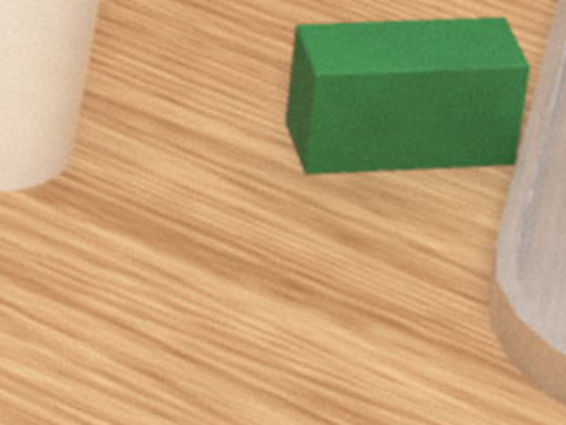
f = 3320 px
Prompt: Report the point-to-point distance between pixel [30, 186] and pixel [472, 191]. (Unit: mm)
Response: They're about 132 mm apart.

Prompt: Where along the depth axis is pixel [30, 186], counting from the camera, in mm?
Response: It's 971 mm away.

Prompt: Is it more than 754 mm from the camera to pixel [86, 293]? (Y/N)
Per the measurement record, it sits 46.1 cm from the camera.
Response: N

